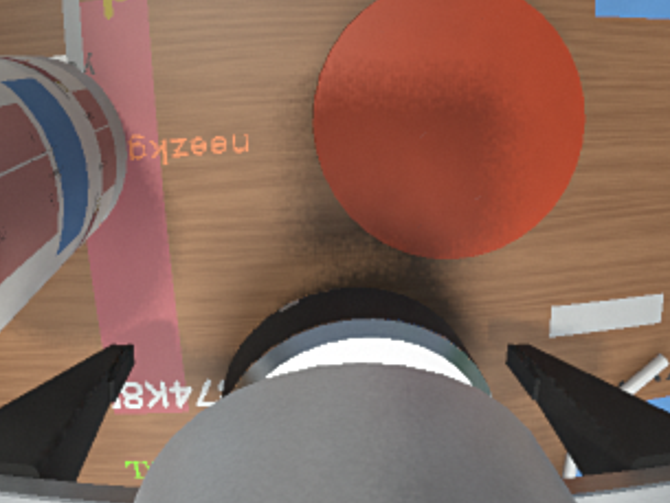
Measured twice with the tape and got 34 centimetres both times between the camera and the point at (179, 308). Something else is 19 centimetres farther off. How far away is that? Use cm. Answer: 53
